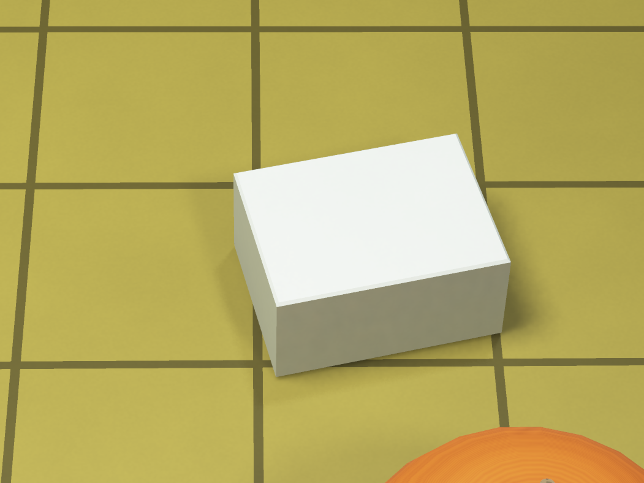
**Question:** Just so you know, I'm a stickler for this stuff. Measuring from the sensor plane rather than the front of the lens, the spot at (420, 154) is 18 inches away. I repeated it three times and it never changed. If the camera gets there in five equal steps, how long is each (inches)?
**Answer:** 3.6

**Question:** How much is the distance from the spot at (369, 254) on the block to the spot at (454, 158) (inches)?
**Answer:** 1.3

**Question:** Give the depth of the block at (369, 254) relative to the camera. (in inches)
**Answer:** 17.3

